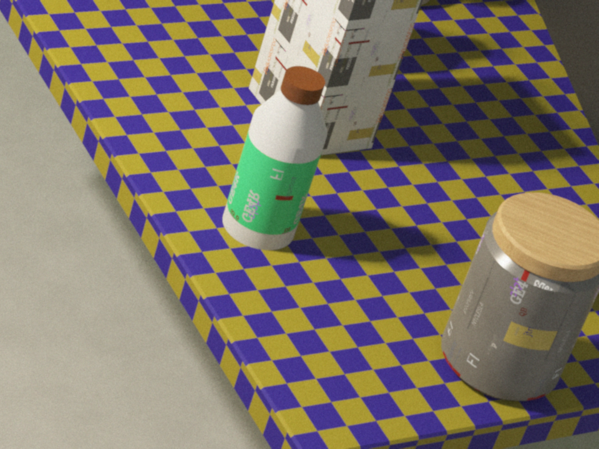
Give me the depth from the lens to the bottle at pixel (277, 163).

1.54 m

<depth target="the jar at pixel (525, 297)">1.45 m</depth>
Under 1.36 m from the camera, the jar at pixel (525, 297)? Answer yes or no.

No

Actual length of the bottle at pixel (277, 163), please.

0.14 m

